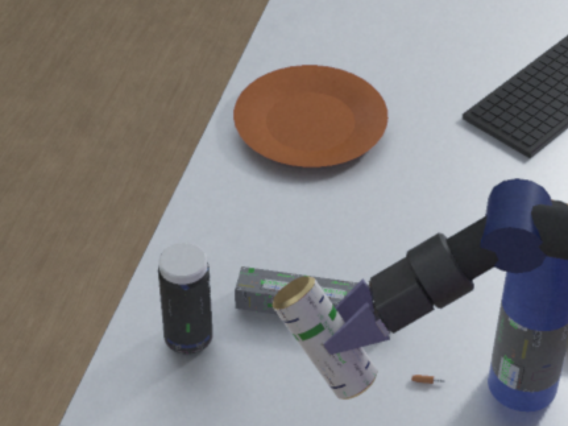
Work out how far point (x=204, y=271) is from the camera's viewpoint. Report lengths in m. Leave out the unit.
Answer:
1.68
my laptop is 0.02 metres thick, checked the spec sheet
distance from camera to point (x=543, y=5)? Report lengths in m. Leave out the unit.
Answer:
2.3
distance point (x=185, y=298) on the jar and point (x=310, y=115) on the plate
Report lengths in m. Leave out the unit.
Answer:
0.51
